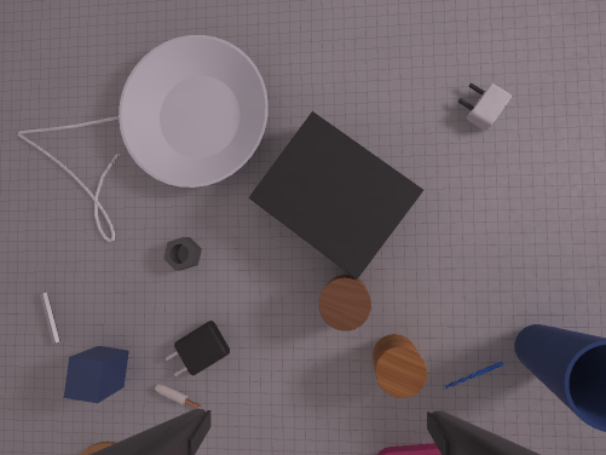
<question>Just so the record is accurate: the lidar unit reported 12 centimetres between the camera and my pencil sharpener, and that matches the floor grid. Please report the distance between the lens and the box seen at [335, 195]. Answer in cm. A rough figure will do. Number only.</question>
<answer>35</answer>
